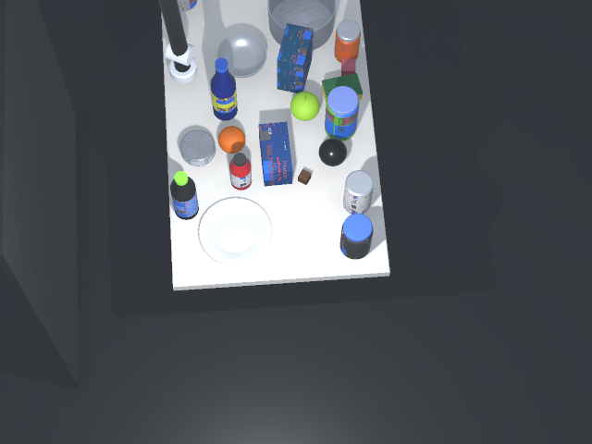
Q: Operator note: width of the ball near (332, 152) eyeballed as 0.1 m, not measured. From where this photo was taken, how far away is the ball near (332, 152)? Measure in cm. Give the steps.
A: Real span ≈ 6.6 cm
Edges: (318, 152), (346, 152)
Span in pixels = 346 - 318 = 28 px
Focal length ≈ 1260 px
Depth = focal length × real span / span in pixels = 1260 × 6.6 / 28 = 297.0 cm
